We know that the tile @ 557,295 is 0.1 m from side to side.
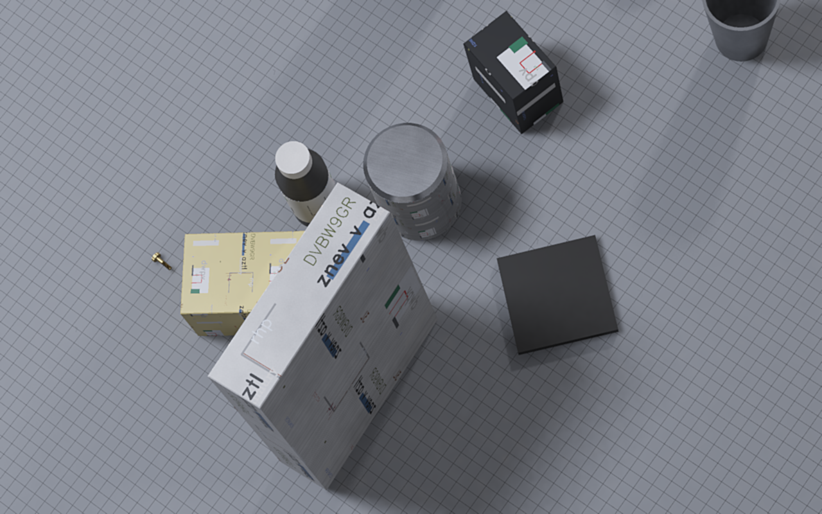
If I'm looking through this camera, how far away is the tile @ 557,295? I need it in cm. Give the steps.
Actual span ~ 10.0 cm, as given
Edges: (507, 306), (606, 283)
Span in the image = sqrt((606 - 507)**2 + (306 - 283)**2) = 102 px
Focal length ~ 2230 px
Depth = focal length * actual span / span in the image = 2230 * 10.0 / 102 = 218.6 cm
